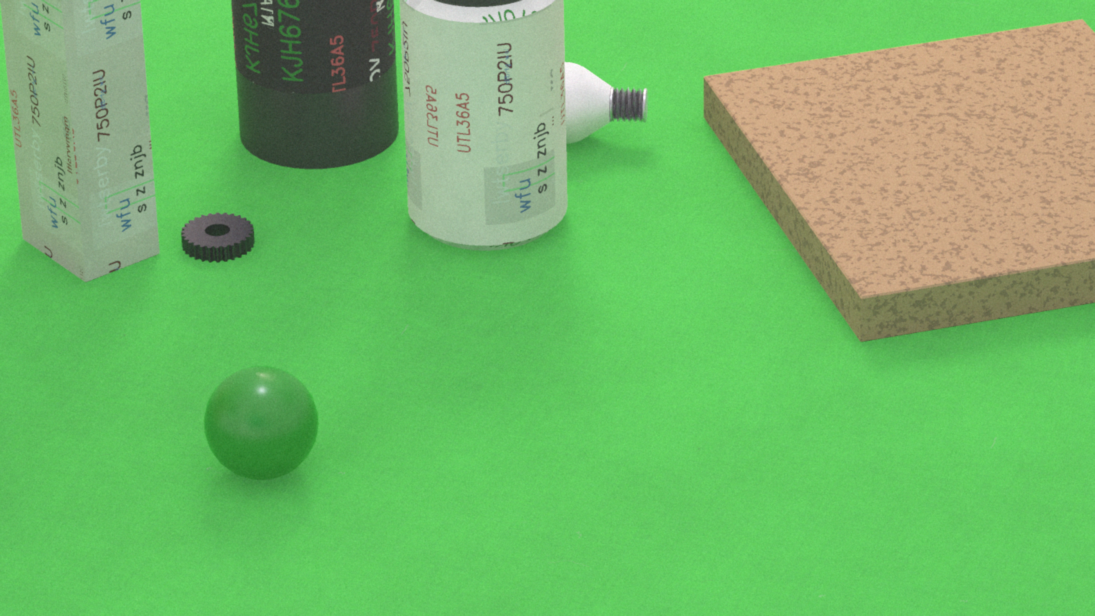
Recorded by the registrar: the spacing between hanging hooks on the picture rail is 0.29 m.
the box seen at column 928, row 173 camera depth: 1.87 m
